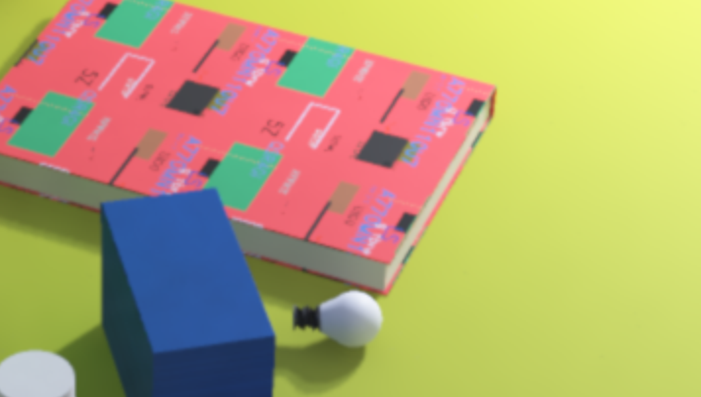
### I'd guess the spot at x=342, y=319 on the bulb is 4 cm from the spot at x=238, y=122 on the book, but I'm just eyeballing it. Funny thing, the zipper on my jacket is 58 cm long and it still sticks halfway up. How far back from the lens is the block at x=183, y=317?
112.4 cm

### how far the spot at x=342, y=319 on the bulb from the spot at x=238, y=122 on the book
14.7 cm

